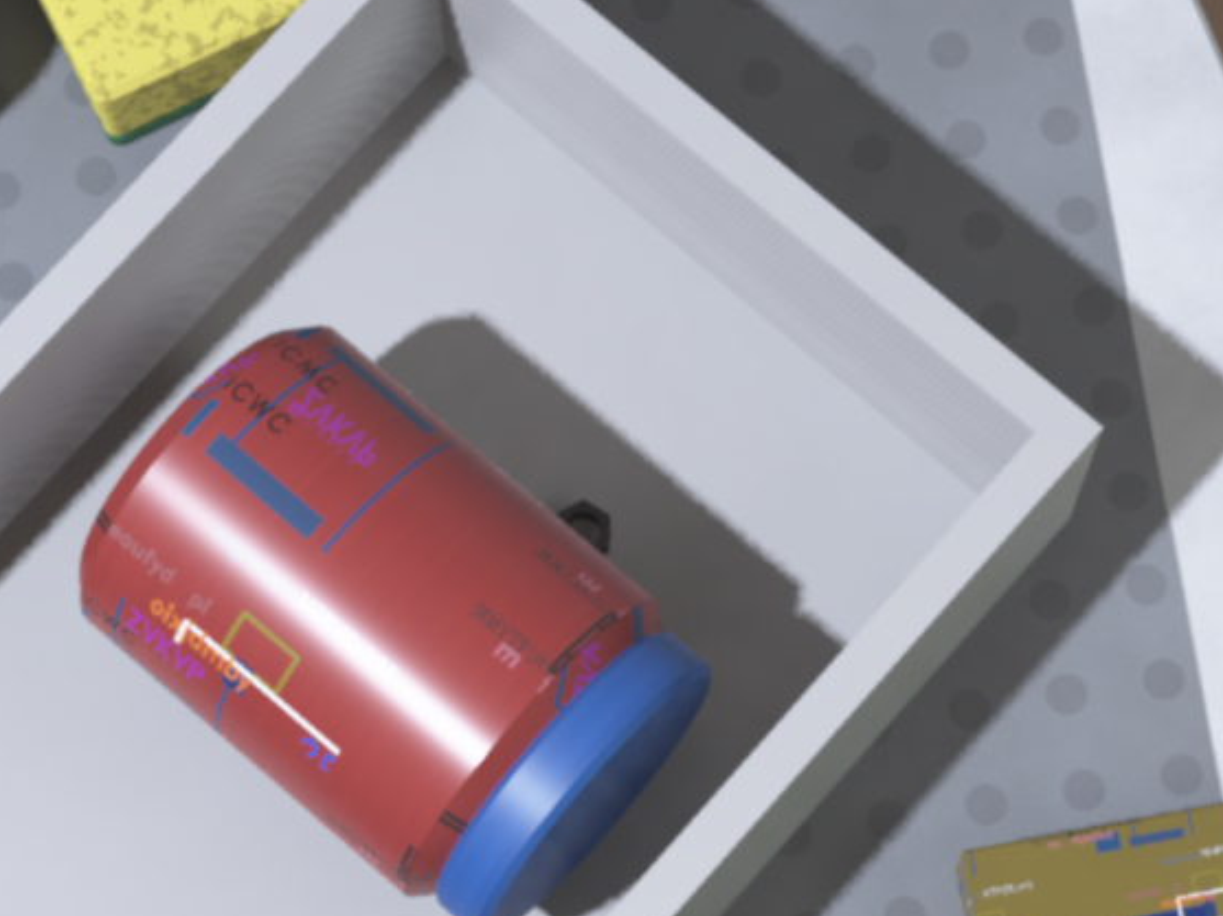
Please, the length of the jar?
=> about 13.6 cm
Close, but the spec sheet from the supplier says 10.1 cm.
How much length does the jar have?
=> 10.1 cm
